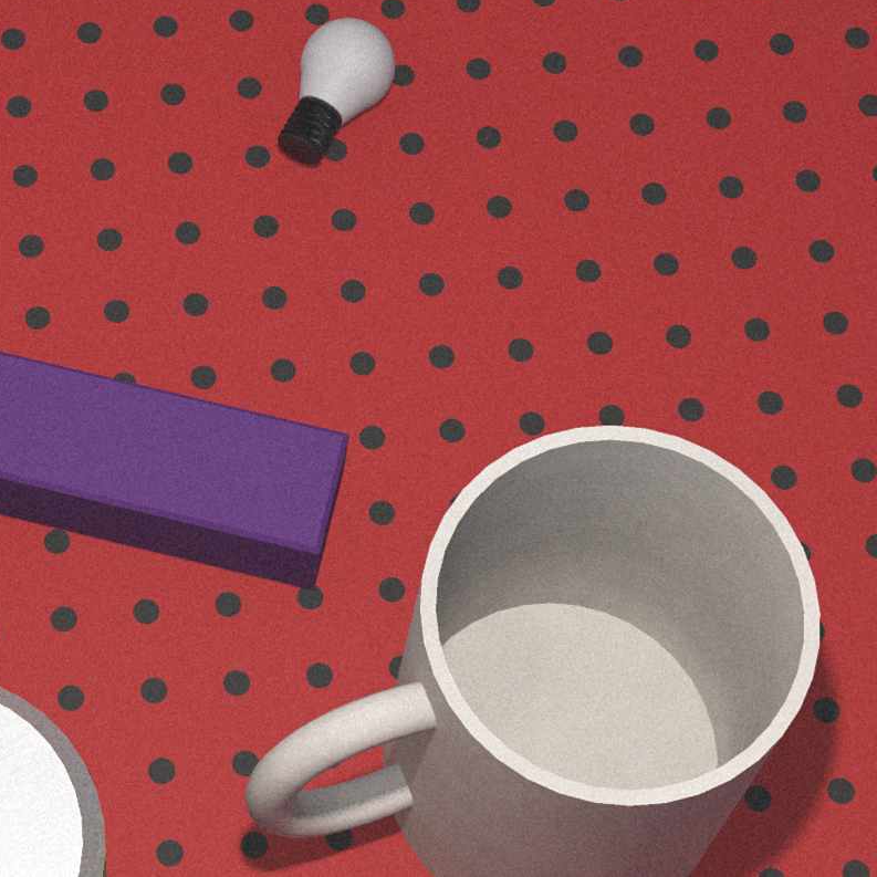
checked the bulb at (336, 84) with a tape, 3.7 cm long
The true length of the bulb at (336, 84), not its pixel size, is 3.7 cm.
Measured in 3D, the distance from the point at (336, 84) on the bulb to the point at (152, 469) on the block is 11.6 cm.
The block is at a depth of 74.1 cm.
